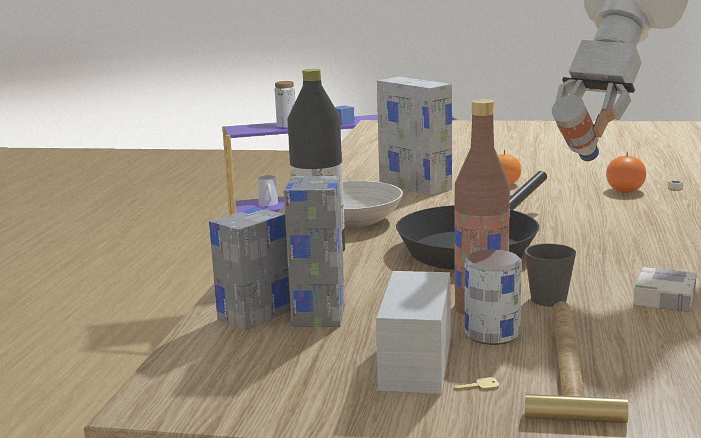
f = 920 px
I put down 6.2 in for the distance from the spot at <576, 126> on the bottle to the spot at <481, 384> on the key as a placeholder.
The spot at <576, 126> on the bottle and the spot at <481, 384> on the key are 16.7 in apart.
